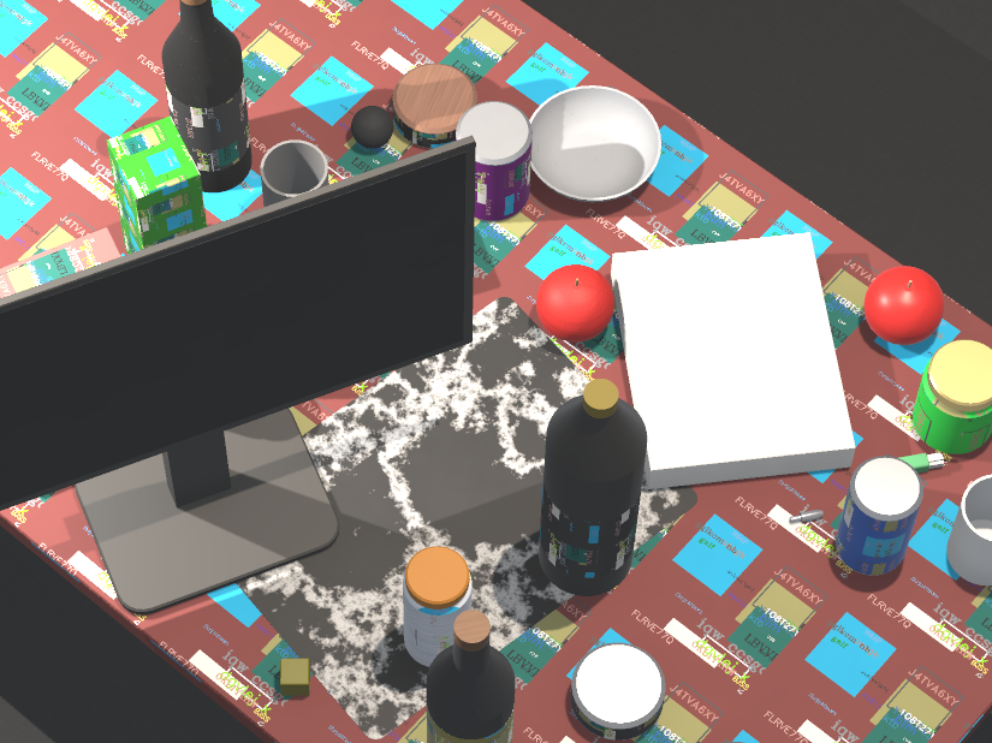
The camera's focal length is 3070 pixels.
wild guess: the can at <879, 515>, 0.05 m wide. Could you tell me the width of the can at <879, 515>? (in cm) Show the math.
Distance ≈ 277.5 cm
Opposite edges: (844, 505), (913, 525)
Size in the image = √((913 - 844)² + (525 - 505)²) = 72 px
True size = distance · size in the image / focal length = 277.5 · 72 / 3070 = 6.5 cm
